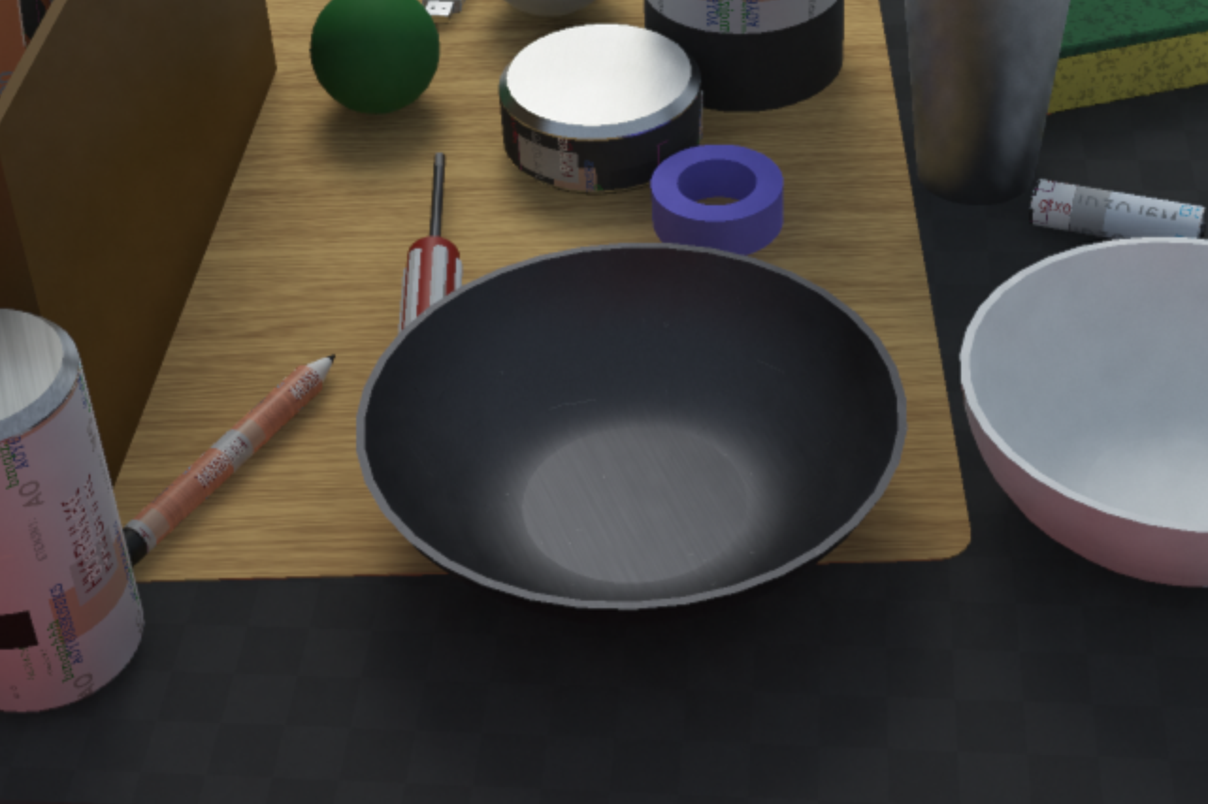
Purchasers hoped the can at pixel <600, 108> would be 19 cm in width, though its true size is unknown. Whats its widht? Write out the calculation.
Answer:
Distance ≈ 93.7 cm
Opposite edges: (502, 109), (701, 109)
Span in the image = 701 - 502 = 199 px
Focal length ≈ 2270 px
True span = distance × span in the image / focal length = 93.7 × 199 / 2270 = 8.2 cm
